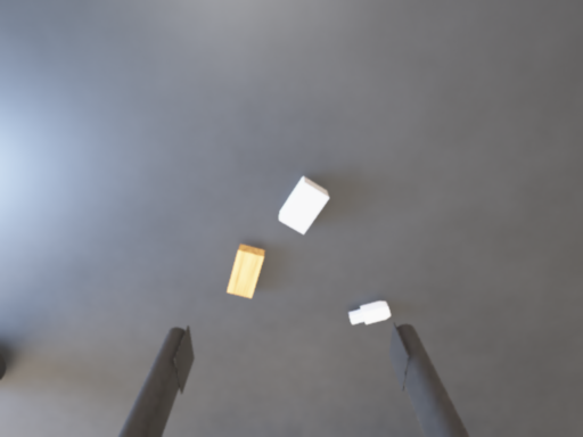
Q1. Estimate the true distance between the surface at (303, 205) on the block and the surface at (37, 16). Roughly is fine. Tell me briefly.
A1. Roughly 28 centimeters.

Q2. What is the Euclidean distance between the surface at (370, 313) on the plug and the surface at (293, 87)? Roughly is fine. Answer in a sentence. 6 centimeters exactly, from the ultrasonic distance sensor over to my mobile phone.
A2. The distance is about 26 centimeters.

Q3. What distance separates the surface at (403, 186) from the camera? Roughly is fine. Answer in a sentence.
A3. Its depth is about 34 centimeters.

